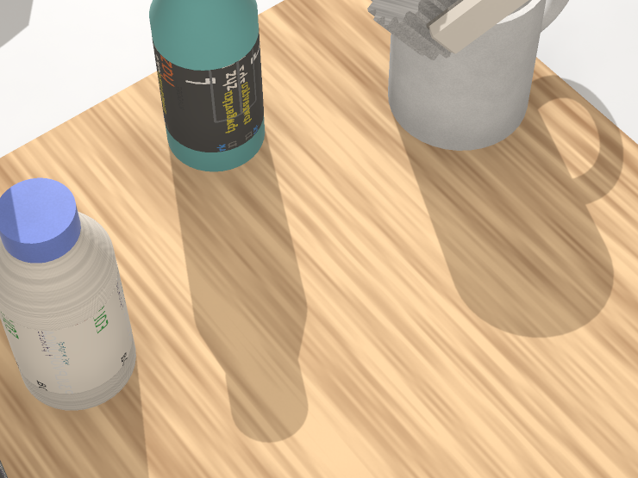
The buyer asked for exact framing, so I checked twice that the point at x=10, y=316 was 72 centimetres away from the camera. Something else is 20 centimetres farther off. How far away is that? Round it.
92 centimetres.
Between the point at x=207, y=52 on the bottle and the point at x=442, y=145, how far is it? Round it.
18 centimetres.
